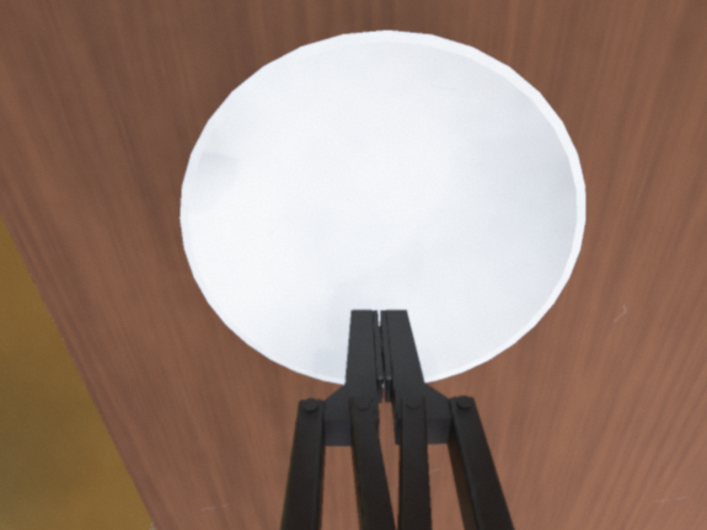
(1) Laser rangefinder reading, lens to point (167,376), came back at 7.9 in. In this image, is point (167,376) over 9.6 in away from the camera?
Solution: No.
